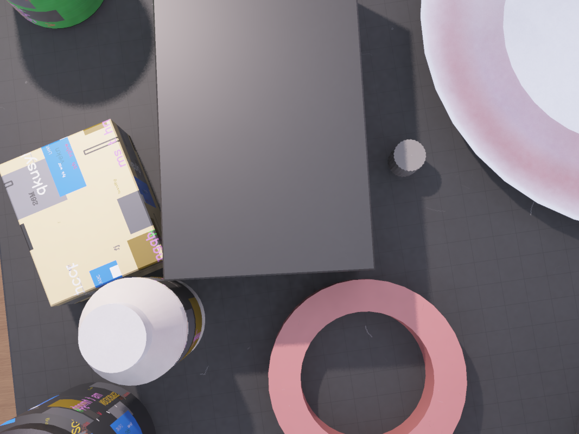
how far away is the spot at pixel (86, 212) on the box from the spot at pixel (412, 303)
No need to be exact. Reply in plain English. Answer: Just about 19 cm.
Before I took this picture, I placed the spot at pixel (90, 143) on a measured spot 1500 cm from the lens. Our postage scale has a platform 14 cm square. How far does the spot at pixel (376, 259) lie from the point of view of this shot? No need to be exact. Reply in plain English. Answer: Depth: 41 cm.
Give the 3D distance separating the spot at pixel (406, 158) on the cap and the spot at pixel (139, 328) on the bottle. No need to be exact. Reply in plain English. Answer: The distance is about 19 cm.
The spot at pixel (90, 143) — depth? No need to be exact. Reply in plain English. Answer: About 37 cm, going by the photo. Is 1500 cm a typo?
